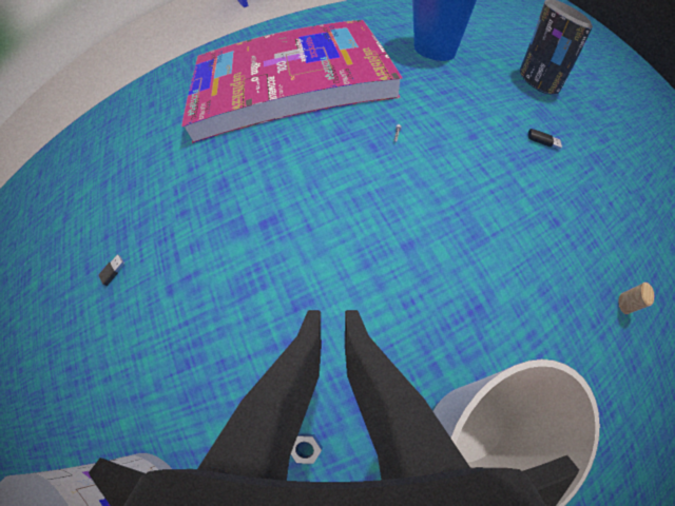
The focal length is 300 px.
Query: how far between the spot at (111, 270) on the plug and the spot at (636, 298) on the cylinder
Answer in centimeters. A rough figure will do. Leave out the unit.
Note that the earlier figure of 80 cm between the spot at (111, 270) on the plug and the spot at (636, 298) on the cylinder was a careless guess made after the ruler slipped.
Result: 48
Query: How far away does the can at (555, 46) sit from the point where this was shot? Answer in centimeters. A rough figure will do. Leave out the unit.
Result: 24
